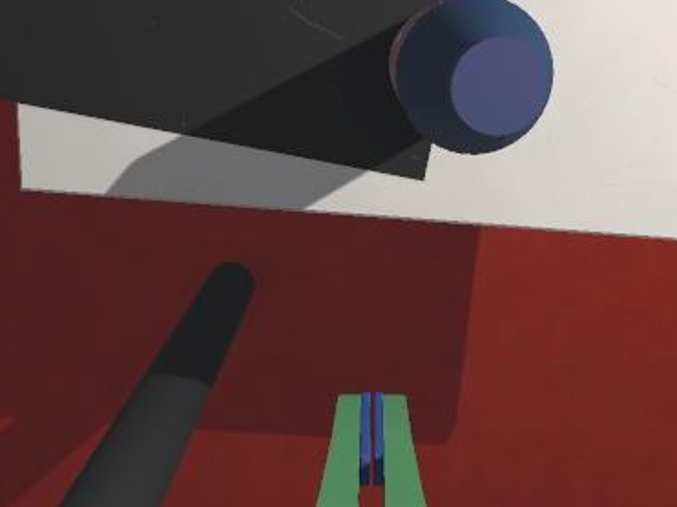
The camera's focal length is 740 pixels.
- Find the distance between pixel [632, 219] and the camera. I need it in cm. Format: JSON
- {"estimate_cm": 41.2}
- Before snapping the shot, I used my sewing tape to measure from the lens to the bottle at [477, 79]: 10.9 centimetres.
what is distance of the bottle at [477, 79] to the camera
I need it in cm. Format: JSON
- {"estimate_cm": 10.9}
